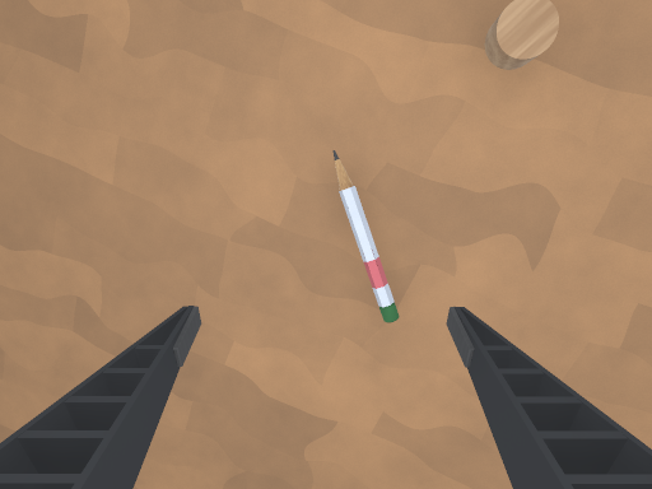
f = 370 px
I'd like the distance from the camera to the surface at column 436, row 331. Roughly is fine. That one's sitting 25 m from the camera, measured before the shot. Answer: I think there's been a mix-up: it looks like 25 centimetres, not 25 m.
